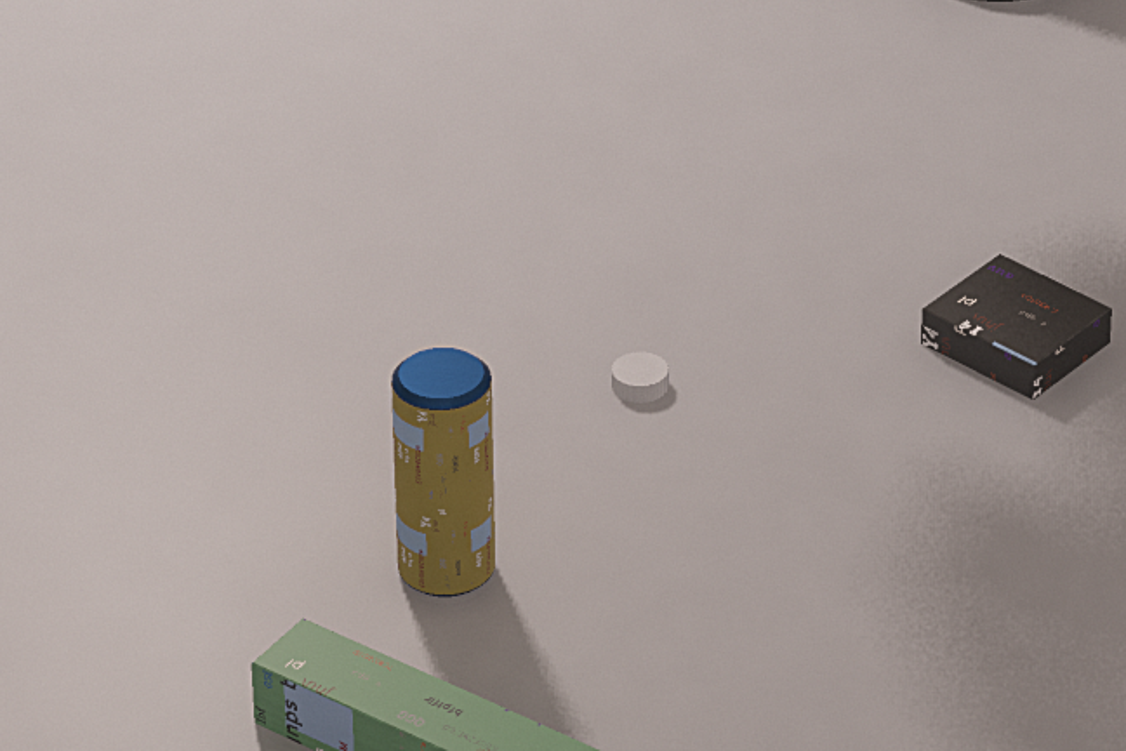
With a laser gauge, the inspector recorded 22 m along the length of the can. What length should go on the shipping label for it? It looks closer to 0.14 m, so I'd double-check that 22 m.
